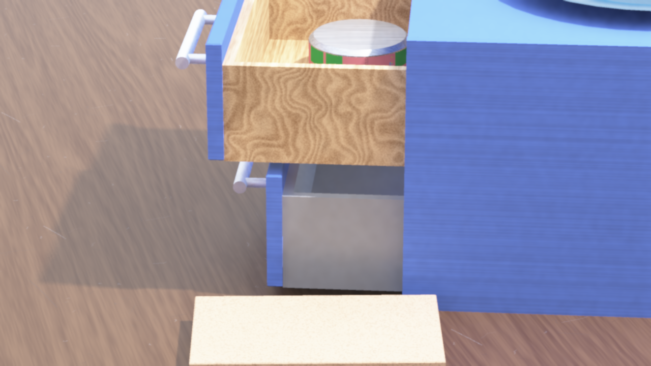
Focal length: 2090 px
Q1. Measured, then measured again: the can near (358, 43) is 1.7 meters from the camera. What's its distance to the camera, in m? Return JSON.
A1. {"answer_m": 1.7}

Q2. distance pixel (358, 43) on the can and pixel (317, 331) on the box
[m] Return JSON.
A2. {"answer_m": 0.29}

